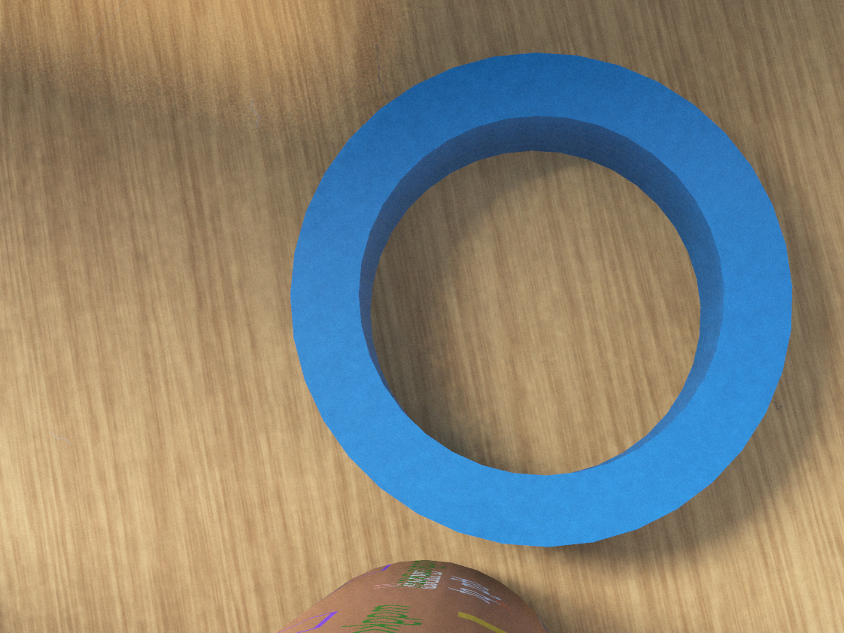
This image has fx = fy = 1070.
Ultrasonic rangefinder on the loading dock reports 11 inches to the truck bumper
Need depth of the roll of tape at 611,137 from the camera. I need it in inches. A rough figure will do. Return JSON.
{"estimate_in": 9}

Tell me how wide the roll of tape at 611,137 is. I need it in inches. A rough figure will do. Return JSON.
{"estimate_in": 4}

